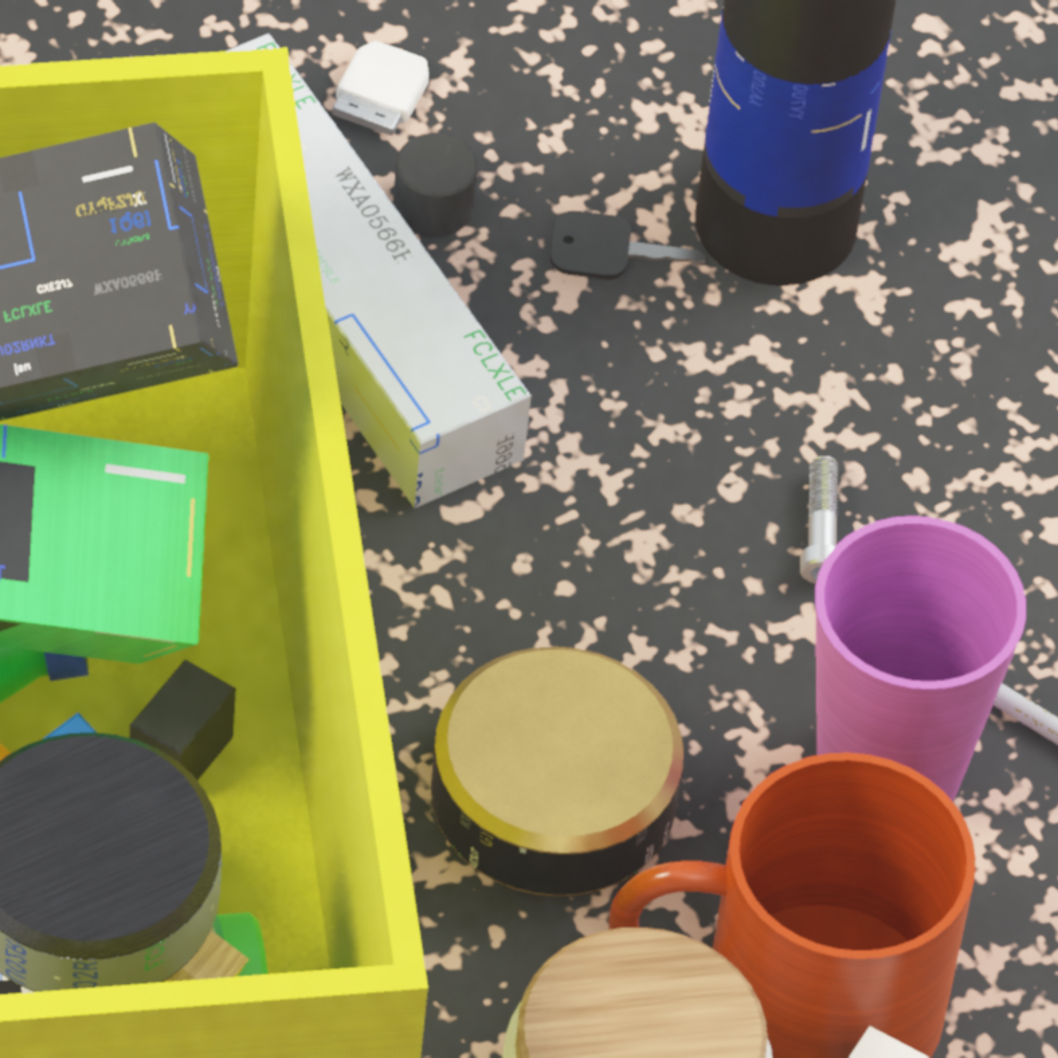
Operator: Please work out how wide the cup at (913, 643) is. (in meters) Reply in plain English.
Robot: Looks like 0.07 m.
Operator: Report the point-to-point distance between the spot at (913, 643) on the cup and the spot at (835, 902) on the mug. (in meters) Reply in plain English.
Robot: ~0.1 m
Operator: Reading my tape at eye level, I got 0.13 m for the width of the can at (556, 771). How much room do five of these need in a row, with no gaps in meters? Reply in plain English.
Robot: That would be 0.65 m.
